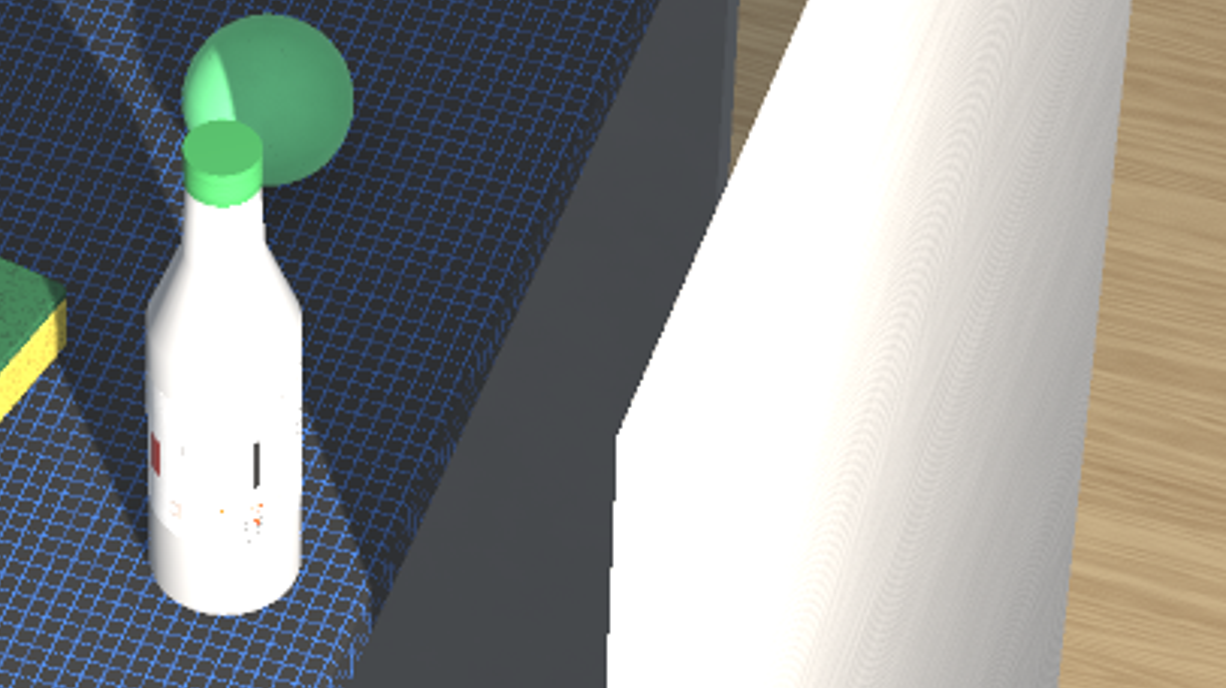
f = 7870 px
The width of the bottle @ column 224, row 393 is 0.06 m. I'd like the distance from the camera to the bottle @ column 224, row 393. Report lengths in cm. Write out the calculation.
True span ≈ 6.0 cm, as given
Edges: (149, 368), (300, 368)
Span in pixels = 300 - 149 = 151 px
Distance = focal length × true span / span in pixels = 7870 × 6.0 / 151 = 312.7 cm
